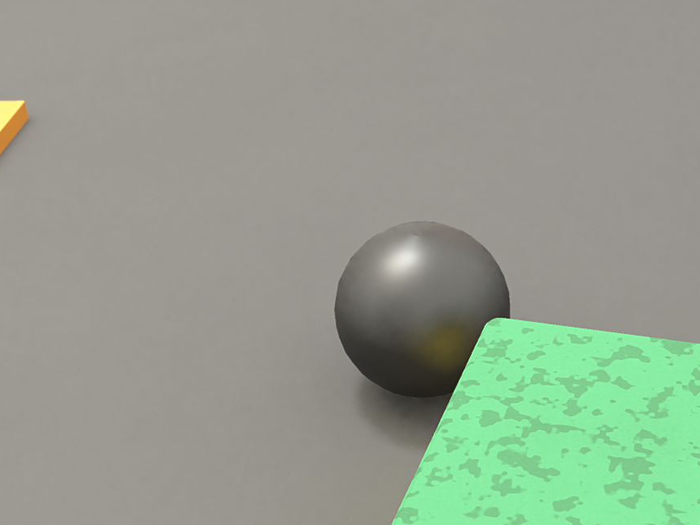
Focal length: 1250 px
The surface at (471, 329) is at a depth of 266 millimeters.
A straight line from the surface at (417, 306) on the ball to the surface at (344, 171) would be 131 millimeters long.
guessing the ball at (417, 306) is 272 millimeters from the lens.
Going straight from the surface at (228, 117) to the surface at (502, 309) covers 183 millimeters.
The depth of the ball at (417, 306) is 263 millimeters.
